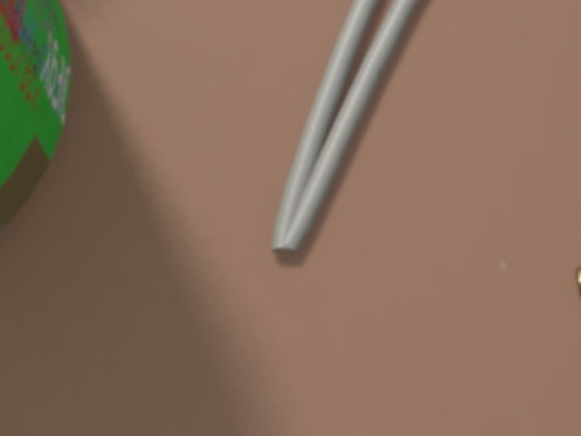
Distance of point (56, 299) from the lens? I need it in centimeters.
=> Its depth is about 98.7 cm.
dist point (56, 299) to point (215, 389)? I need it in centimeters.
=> Straight line: 3.6 cm.
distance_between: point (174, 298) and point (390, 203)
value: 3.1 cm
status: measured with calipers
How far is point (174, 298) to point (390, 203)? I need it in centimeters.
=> That's given as 3.1 cm.
